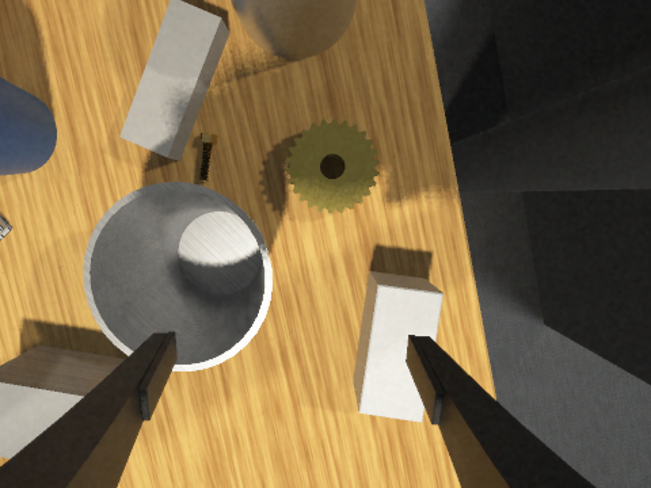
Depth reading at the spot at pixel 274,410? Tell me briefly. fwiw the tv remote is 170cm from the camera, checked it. About 29.1cm.
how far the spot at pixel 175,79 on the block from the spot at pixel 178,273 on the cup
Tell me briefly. Around 11.2cm.
